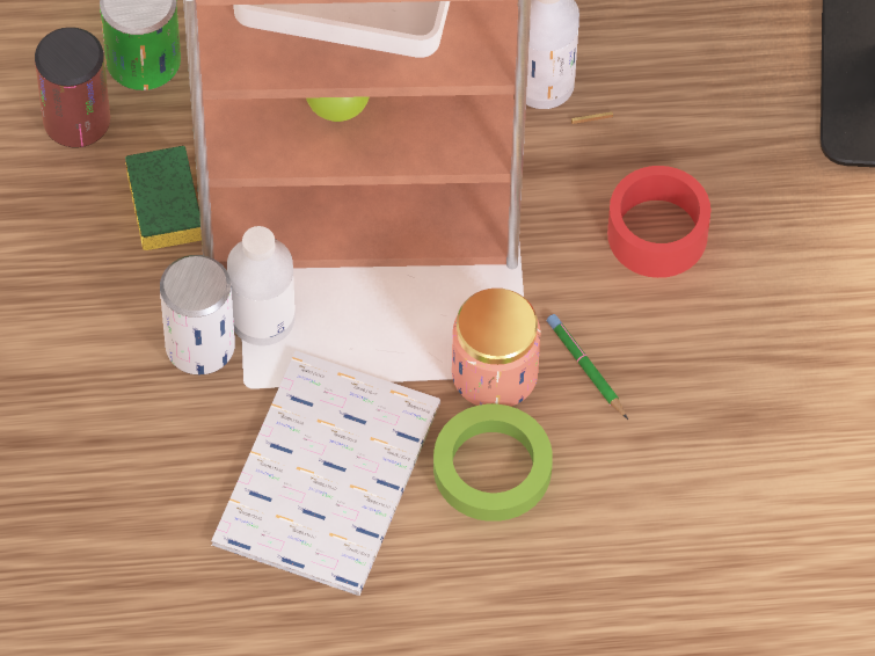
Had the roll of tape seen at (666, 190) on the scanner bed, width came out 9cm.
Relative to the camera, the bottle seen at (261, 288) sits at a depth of 379cm.
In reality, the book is 14cm wide.
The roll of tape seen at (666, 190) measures 9cm across.
